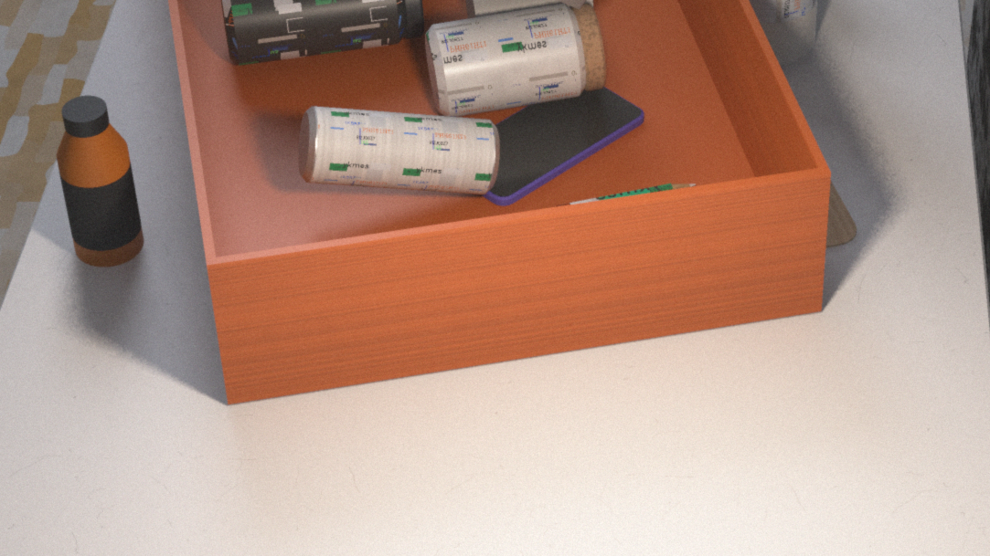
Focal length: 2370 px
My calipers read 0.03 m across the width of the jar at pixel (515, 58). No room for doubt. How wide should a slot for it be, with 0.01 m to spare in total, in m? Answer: 0.04 m.
